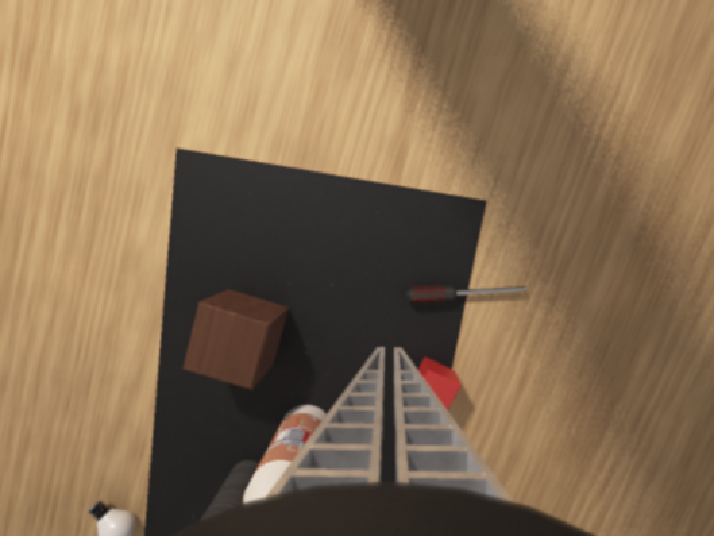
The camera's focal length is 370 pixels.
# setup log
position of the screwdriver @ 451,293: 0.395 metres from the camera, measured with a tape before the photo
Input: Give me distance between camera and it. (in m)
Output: Based on your figure, 0.395 metres.
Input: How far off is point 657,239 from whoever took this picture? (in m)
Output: The camera is 0.385 metres from point 657,239.
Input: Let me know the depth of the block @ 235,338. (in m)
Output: 0.365 metres from the camera.
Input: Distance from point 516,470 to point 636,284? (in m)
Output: It comes to 0.259 metres.
